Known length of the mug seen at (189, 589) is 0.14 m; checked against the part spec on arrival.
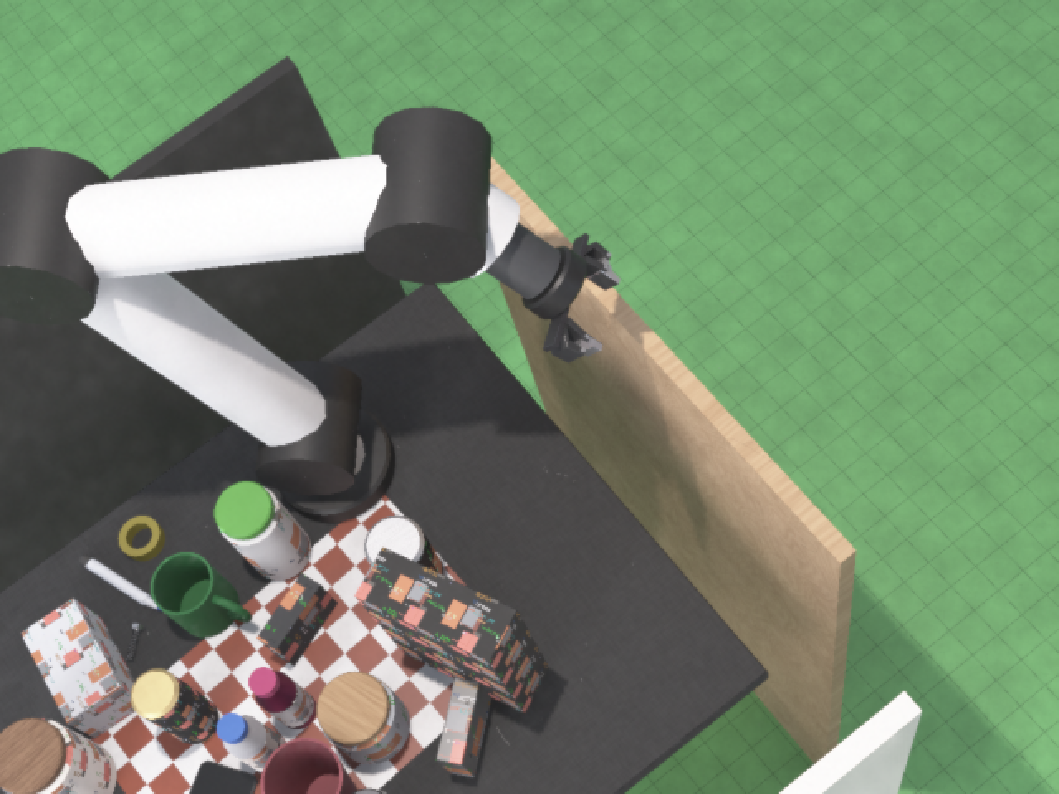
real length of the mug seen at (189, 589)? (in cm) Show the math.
Real span ~ 14.0 cm (from the question)
So the length is 14.0 cm.
